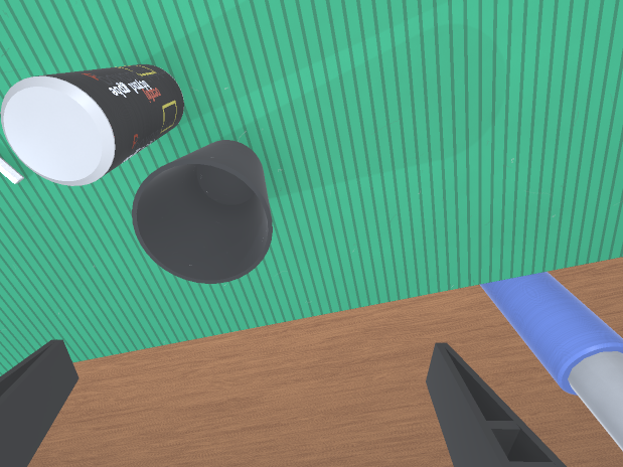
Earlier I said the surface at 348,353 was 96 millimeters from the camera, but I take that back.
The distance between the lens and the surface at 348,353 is 1492 millimeters.
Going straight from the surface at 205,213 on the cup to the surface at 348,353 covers 1329 millimeters.
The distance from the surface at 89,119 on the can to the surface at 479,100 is 283 millimeters.
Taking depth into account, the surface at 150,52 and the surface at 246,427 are 1822 millimeters apart.
